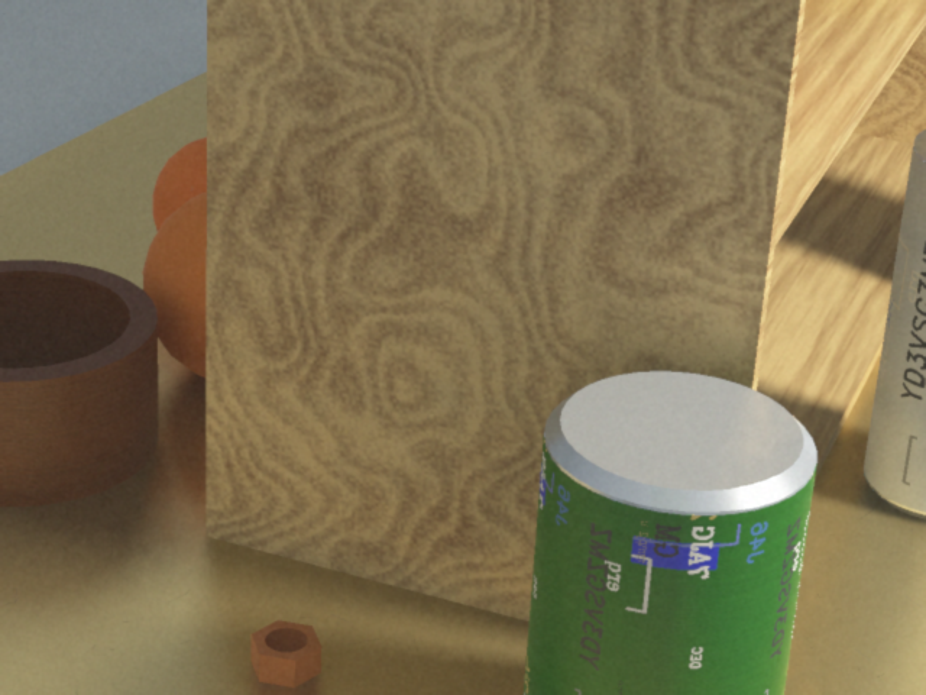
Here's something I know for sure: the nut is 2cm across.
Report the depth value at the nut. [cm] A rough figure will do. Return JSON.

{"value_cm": 67}

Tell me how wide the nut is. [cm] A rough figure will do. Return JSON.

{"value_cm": 2}

